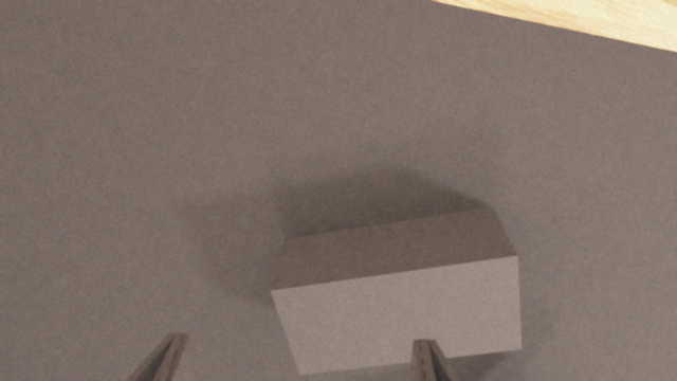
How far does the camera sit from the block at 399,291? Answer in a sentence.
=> The block at 399,291 has a depth from the camera of 0.184 m.
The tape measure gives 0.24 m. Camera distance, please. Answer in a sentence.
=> The z-distance from the camera to the block at 399,291 is 0.24 m.
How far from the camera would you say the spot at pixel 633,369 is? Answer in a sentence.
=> The range from the camera to the spot at pixel 633,369 is 0.324 m.
